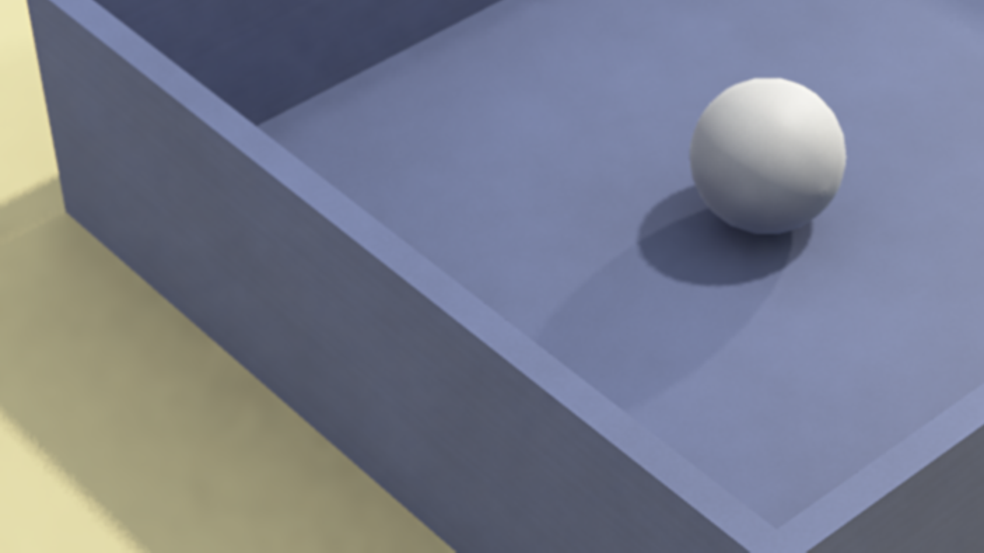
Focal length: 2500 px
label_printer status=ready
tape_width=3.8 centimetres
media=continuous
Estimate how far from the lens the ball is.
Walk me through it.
Physical span ≈ 3.9 cm
Opposite edges: (689, 156), (844, 156)
Apparent span = 844 − 689 = 155 px
Depth = focal length × physical span / apparent span = 2500 × 3.9 / 155 = 62.9 cm
